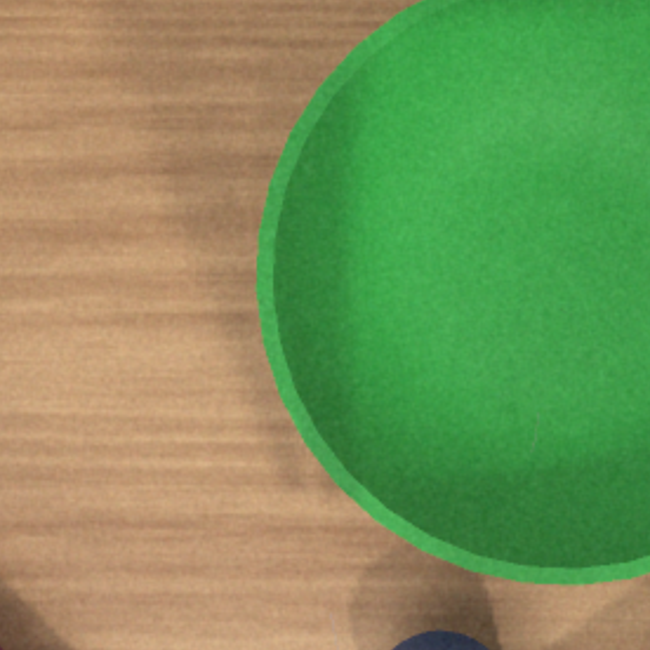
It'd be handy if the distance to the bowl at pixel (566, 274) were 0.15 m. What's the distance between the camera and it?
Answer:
About 0.181 m.
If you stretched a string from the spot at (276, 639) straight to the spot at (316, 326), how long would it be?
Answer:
0.067 m
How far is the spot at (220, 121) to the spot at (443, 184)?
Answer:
Just about 0.048 m.
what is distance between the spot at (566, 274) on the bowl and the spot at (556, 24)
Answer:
0.047 m or so.
